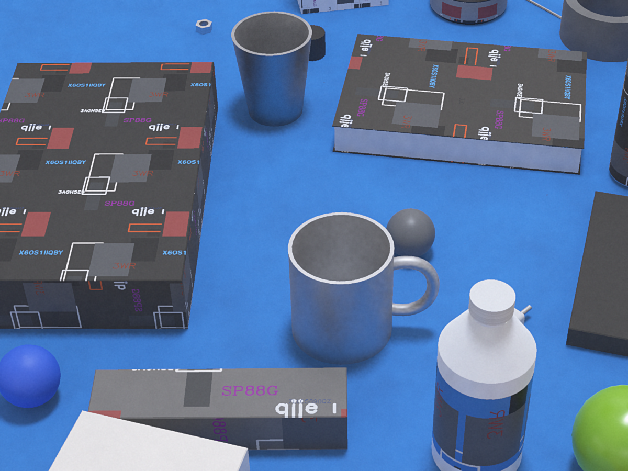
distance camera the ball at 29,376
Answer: 94 cm from the camera.
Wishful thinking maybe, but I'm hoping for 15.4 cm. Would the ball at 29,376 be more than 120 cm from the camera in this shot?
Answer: No.
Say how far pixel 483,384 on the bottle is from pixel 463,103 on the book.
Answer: The distance is about 43.3 cm.
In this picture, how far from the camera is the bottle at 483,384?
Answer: It's roughly 83.2 cm from the lens.
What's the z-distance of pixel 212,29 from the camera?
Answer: About 136.6 cm from the camera.
